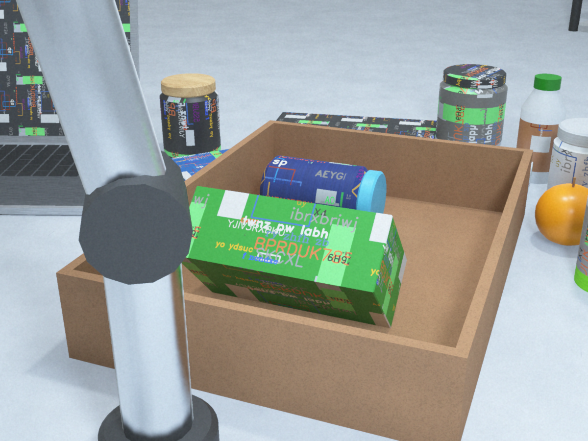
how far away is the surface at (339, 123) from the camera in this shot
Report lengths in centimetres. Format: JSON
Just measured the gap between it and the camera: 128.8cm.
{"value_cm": 128.8}
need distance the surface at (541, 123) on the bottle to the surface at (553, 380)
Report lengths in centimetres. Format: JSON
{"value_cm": 47.7}
